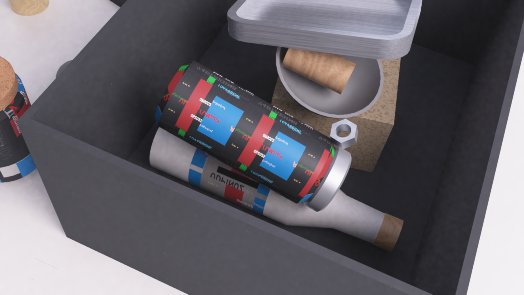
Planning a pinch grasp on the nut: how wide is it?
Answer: roughly 21mm
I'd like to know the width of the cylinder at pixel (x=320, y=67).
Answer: roughly 25mm
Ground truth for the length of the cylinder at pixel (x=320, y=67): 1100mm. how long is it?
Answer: 1100mm can't be right. It looks like about 56mm.
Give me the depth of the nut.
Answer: roughly 451mm
